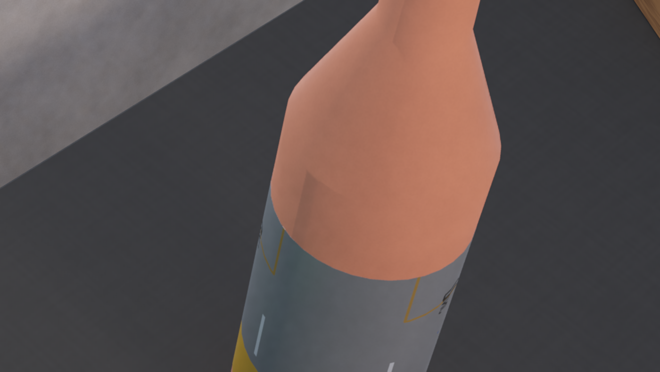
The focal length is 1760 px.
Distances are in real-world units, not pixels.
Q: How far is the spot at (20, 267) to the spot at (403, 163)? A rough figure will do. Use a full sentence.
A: Taking depth into account, the spot at (20, 267) and the spot at (403, 163) are 10 in apart.
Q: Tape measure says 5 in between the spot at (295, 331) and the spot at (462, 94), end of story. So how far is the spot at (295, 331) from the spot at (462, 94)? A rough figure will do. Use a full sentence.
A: The Euclidean distance from the spot at (295, 331) to the spot at (462, 94) measures 5 in.
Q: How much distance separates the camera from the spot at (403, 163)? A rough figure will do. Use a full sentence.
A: In camera coordinates, the spot at (403, 163) has a depth of 24 in.
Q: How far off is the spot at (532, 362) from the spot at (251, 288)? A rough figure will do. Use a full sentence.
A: The Euclidean distance from the spot at (251, 288) to the spot at (532, 362) measures 7 in.
